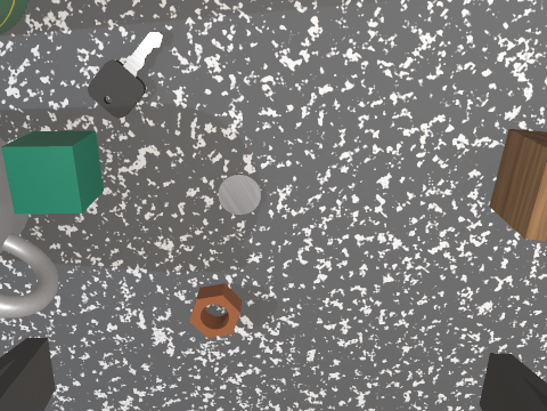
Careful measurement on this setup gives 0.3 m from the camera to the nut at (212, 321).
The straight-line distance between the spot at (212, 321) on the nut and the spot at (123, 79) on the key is 0.143 m.
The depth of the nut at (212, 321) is 0.3 m.
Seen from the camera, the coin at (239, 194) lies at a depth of 0.277 m.
